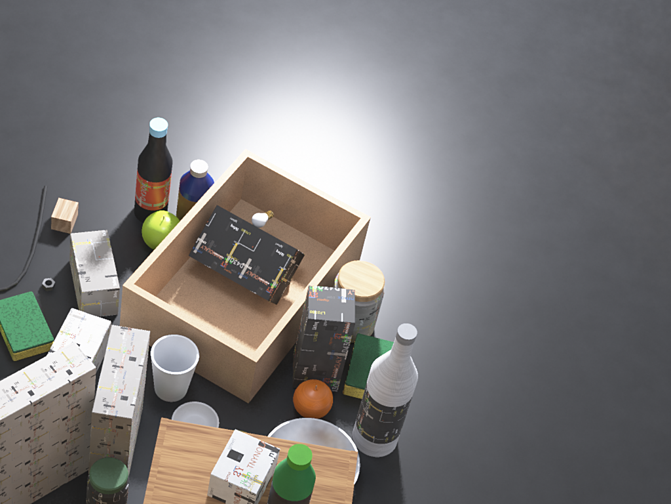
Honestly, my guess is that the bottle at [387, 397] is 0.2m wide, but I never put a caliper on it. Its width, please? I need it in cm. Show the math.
Distance from the camera ≈ 258.8 cm
Opposite edges: (367, 382), (411, 397)
Span in the image = √((411 - 367)² + (397 - 382)²) = 46 px
Focal length ≈ 1640 px
Real span = distance from the camera × span in the image / focal length = 258.8 × 46 / 1640 = 7.3 cm
